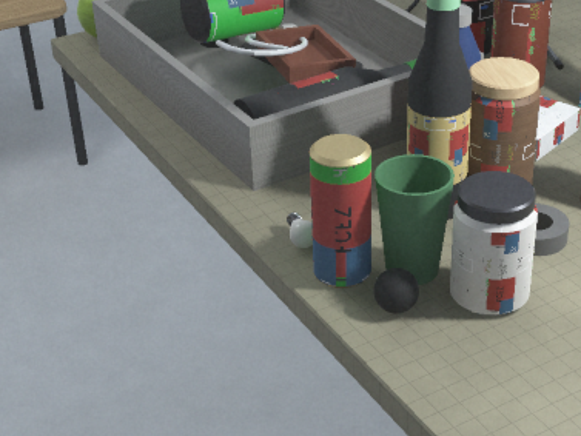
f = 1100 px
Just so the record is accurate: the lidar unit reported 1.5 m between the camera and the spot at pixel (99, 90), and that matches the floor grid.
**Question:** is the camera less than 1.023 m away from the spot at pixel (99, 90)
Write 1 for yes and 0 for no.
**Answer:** 0

